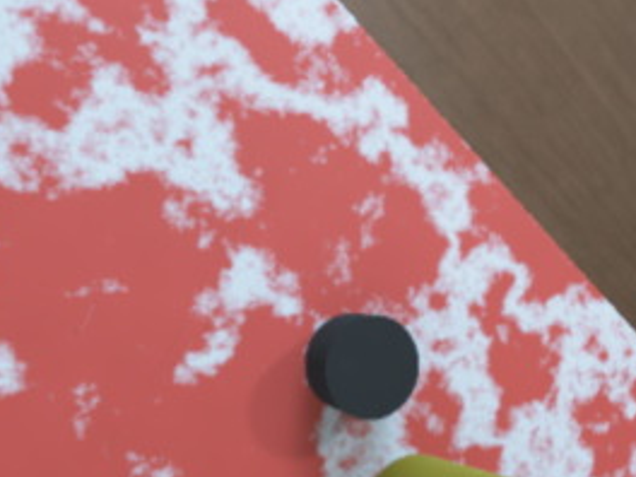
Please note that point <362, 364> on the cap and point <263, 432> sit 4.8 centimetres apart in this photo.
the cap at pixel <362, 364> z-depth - 20.6 centimetres
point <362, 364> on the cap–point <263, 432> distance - 4.8 centimetres
